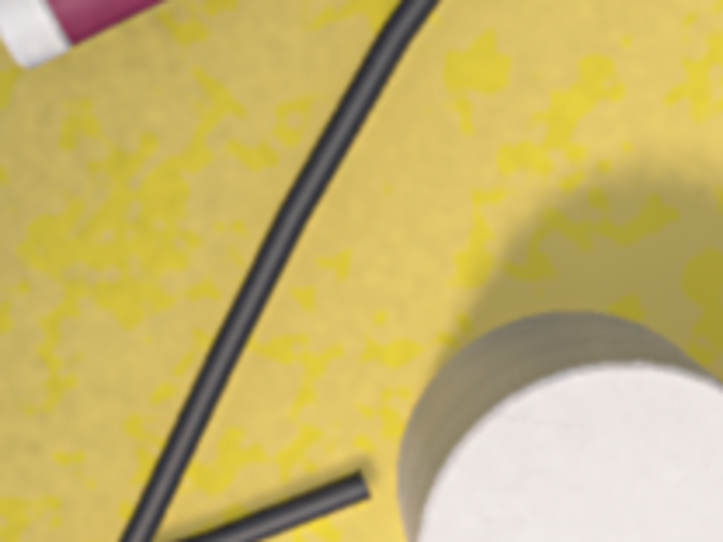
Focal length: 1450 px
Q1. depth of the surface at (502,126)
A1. The camera is 23.7 centimeters from the surface at (502,126).

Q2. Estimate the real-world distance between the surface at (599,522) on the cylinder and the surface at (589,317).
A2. Approximately 4 centimeters.

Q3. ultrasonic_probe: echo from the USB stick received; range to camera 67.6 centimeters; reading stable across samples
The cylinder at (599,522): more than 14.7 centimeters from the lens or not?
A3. yes

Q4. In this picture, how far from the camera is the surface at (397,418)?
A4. 24.4 centimeters.

